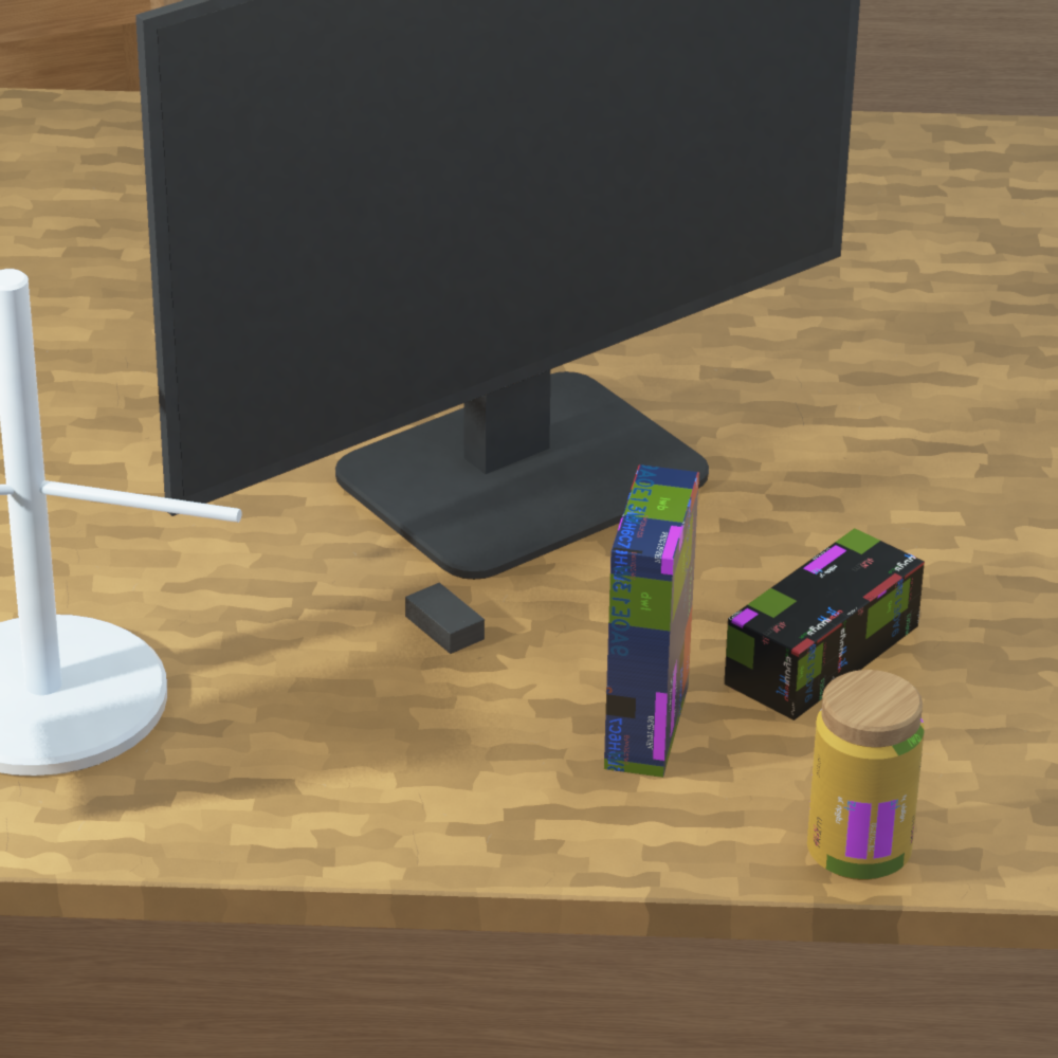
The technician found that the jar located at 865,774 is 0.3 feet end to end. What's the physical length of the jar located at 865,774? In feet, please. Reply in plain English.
The true length of the jar located at 865,774, not its pixel size, is 0.3 feet.
